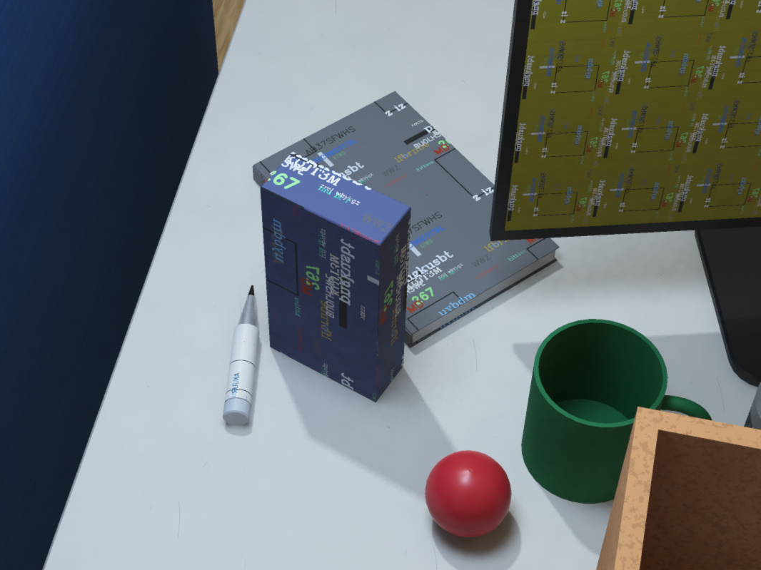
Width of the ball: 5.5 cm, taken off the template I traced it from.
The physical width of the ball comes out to 5.5 cm.
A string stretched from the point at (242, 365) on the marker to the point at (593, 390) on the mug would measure 24.7 cm.
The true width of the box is 9.9 cm.
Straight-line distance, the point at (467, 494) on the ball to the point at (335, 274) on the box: 16.6 cm.
